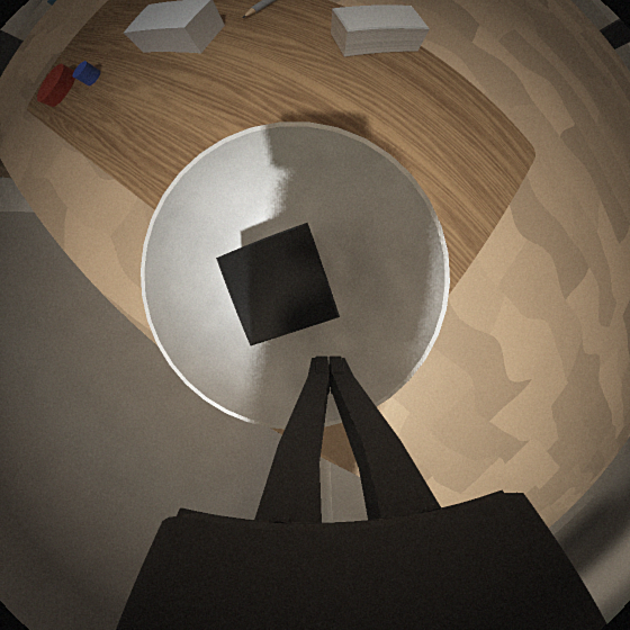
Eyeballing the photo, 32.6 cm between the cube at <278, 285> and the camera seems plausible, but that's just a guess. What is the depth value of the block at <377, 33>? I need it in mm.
The camera sees the block at <377, 33> at a depth of 112 mm.

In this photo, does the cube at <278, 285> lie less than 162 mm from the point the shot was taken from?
yep

